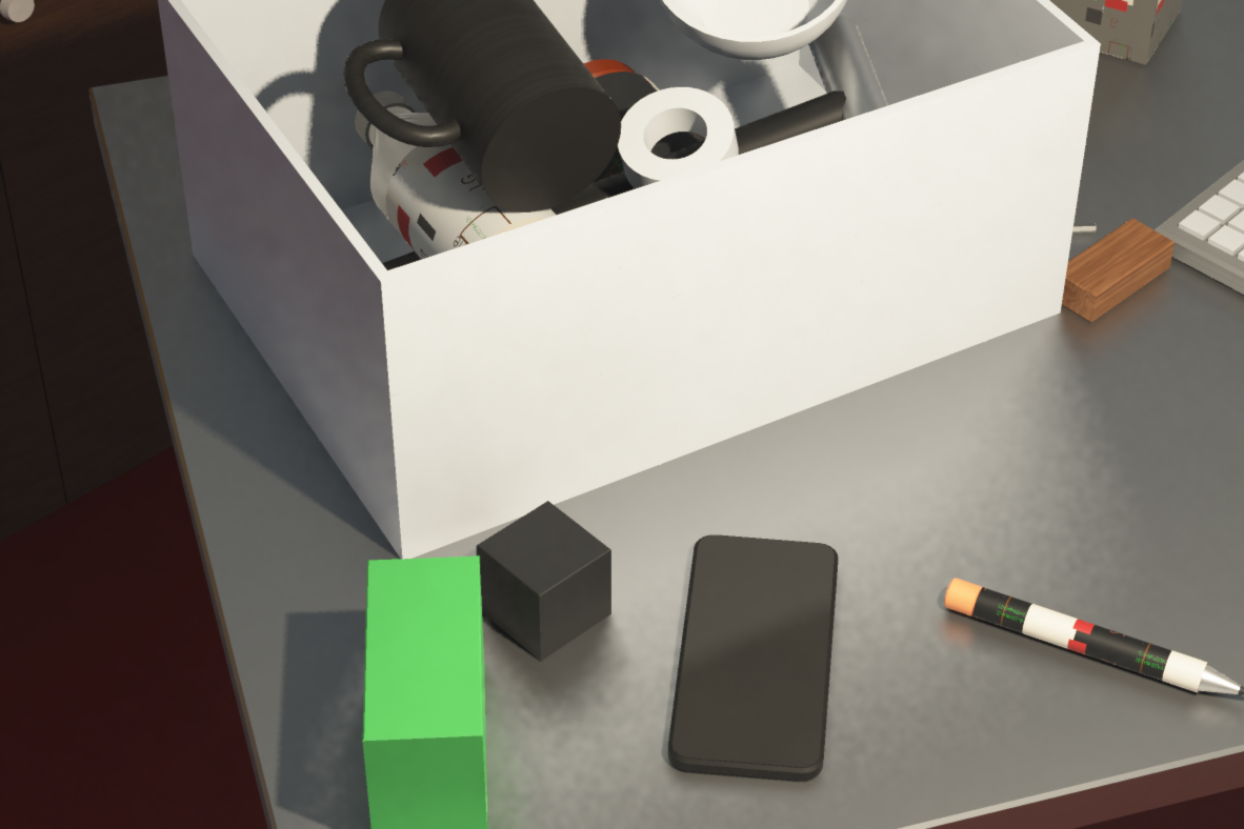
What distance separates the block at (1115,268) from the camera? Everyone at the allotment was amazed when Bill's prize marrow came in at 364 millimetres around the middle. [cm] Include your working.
Actual span ≈ 3.3 cm
Edges: (1096, 242), (1132, 293)
Span in pixels = √((1132 - 1096)² + (293 - 242)²) = 62 px
Focal length ≈ 2630 px
Distance from the camera = focal length · actual span / span in pixels = 2630 · 3.3 / 62 = 140.0 cm
